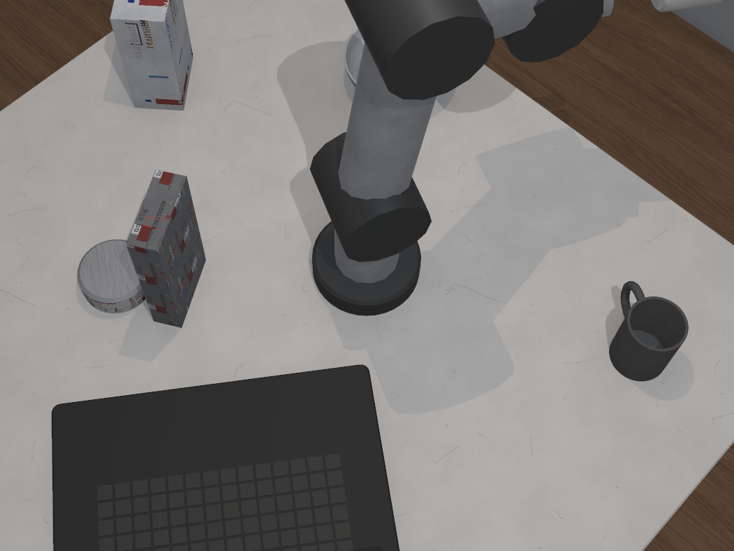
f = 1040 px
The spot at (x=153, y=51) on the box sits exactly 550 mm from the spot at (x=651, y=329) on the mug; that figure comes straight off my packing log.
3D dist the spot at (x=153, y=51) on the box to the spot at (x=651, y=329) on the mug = 550 mm
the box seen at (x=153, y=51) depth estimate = 1016 mm
